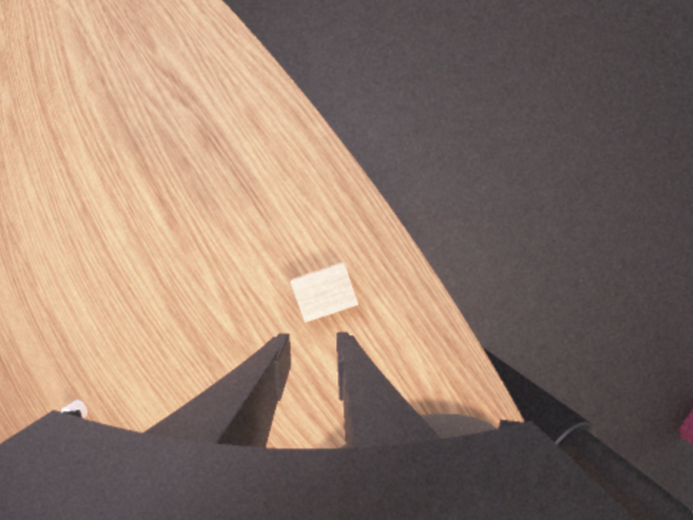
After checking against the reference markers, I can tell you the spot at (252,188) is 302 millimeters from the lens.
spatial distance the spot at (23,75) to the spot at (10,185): 179 millimeters
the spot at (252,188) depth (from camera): 302 millimeters
